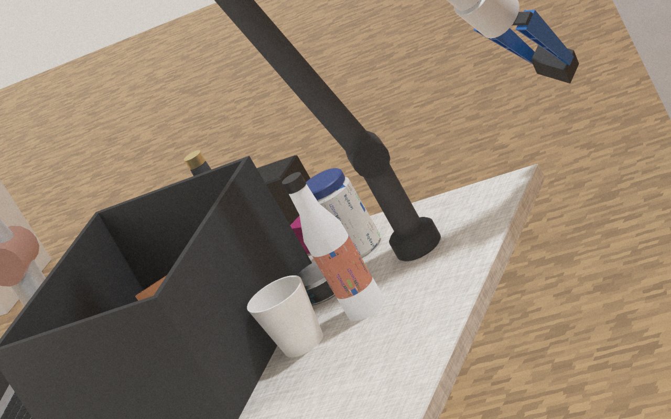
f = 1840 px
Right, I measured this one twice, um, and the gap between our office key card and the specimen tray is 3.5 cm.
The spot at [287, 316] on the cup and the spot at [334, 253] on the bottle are 11 cm apart.
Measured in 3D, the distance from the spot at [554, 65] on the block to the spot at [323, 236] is 43 cm.
